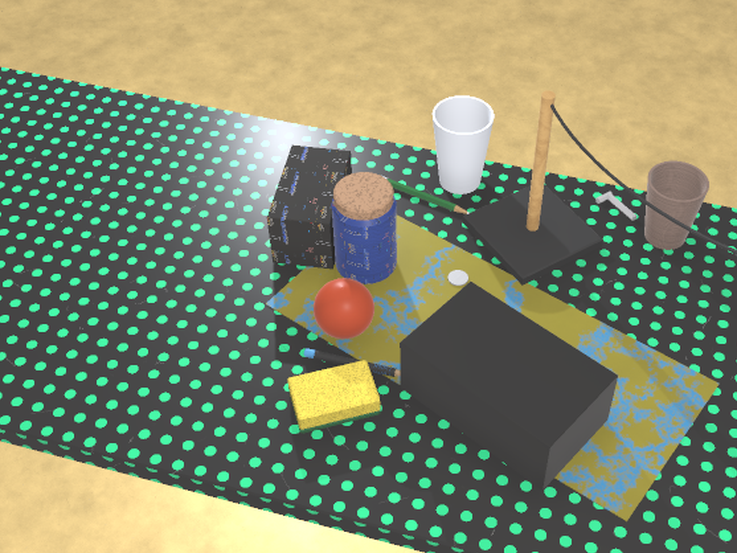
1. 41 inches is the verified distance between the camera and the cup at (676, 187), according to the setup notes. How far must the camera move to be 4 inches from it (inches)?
That would be 37 inches.
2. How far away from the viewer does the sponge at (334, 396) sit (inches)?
35.8 inches.
